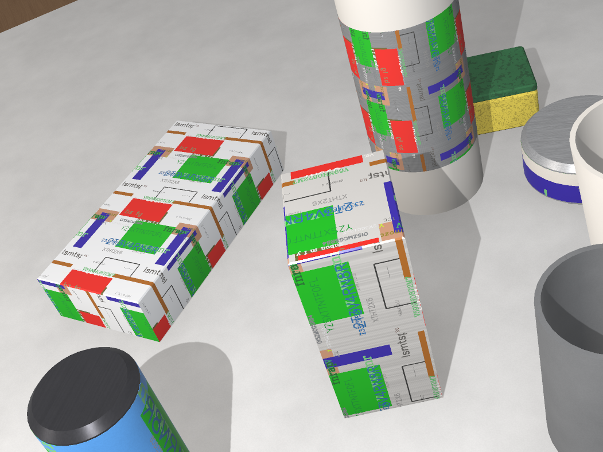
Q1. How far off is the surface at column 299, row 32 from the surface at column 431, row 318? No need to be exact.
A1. 41 cm.

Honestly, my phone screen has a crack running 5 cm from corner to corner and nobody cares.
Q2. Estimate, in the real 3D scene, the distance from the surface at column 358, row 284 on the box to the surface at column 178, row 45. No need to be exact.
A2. 54 cm.

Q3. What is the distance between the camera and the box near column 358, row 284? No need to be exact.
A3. 43 cm.

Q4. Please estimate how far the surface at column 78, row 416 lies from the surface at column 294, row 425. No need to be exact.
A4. 17 cm.

